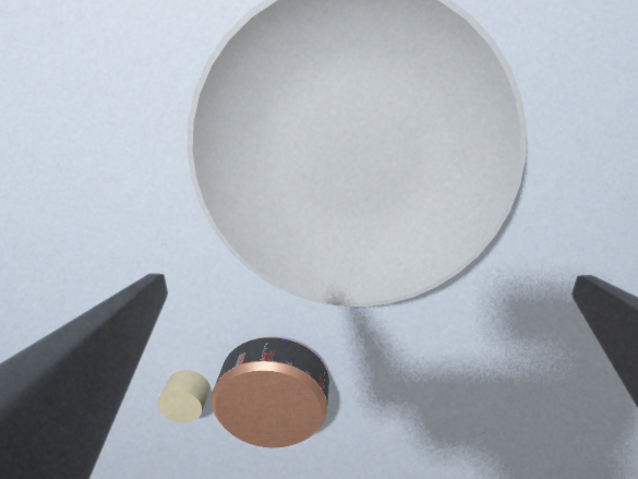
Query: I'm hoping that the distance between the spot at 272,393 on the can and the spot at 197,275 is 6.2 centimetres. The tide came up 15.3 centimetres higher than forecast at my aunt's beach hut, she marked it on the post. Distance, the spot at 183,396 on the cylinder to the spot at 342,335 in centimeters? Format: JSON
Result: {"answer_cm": 12.9}
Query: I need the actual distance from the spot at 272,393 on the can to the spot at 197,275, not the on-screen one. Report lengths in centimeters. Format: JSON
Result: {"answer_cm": 9.8}
